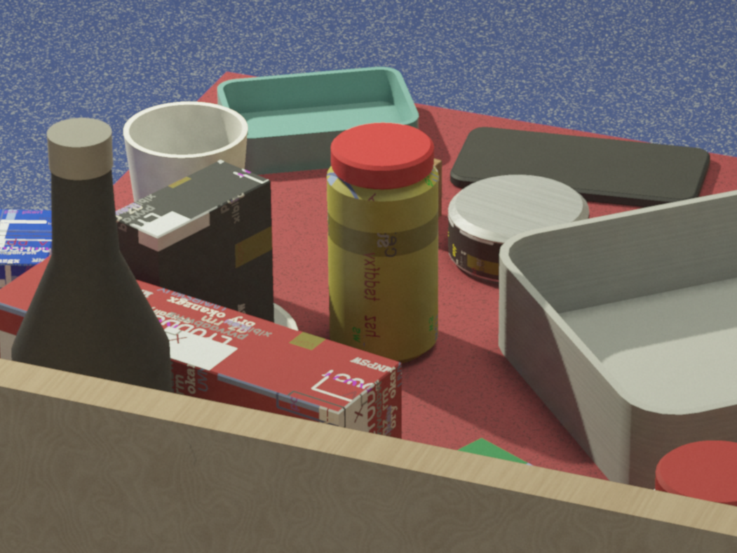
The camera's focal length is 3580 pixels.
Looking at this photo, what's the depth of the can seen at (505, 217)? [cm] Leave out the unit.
214
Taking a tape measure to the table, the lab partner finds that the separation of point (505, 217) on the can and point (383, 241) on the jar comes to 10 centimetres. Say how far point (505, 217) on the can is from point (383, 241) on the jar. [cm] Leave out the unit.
10
